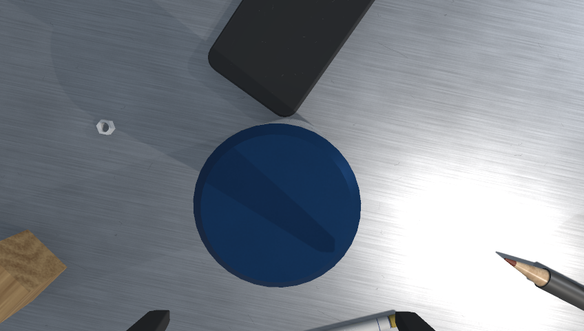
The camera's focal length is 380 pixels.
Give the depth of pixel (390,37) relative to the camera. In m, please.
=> 0.251
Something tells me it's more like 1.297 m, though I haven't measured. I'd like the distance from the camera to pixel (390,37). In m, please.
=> 0.251
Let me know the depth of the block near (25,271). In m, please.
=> 0.249
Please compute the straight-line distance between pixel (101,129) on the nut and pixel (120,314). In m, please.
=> 0.139
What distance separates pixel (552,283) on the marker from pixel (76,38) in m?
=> 0.364
